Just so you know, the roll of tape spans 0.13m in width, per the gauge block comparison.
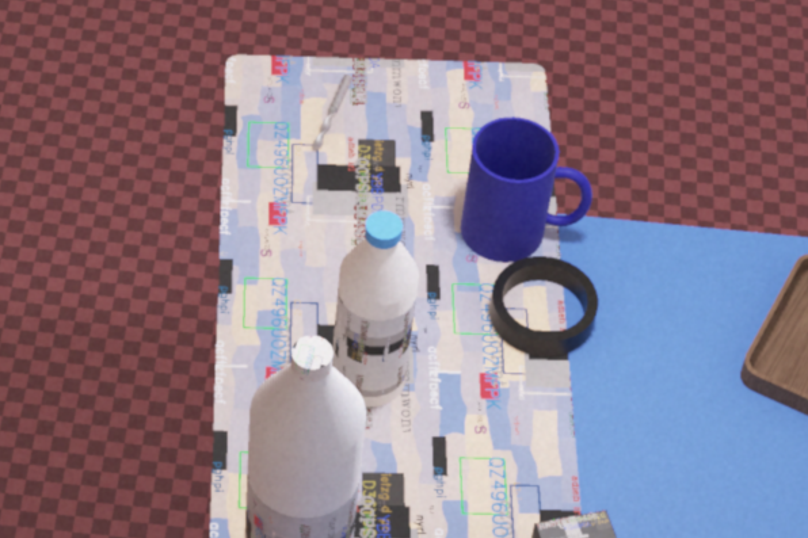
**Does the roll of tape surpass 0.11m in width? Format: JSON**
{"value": true}

